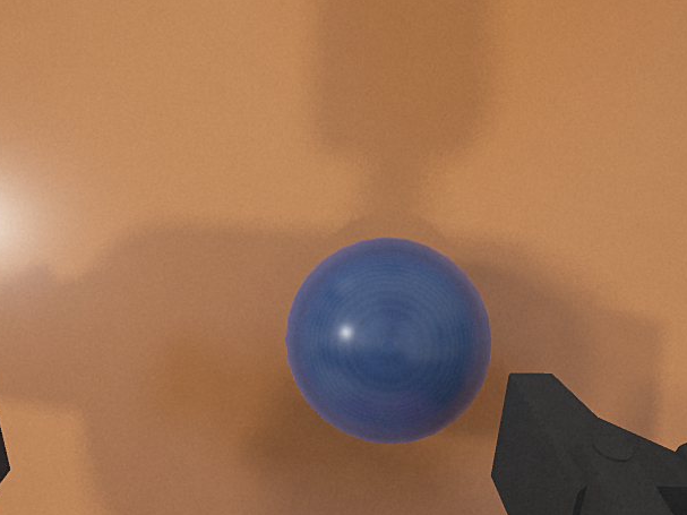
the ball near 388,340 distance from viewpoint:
0.09m
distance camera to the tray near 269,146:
0.14m
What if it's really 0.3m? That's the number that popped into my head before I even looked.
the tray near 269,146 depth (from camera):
0.14m
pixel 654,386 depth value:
0.13m
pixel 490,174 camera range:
0.14m
